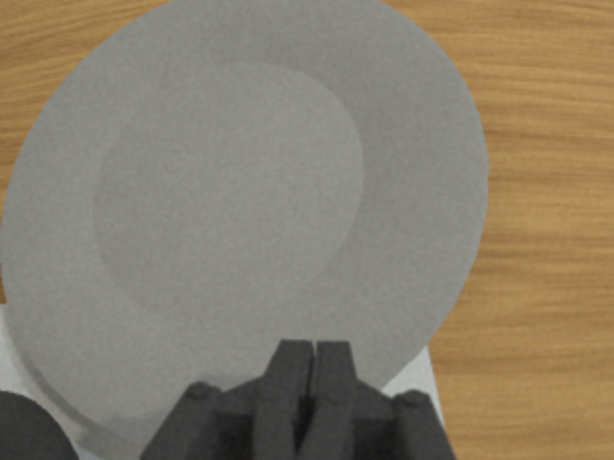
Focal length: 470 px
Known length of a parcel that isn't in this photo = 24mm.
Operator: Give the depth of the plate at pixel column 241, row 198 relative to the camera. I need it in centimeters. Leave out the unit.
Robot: 18
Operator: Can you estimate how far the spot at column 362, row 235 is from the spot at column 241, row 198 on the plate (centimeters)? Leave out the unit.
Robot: 4.9
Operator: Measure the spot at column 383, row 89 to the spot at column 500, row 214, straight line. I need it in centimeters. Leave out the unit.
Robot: 6.7
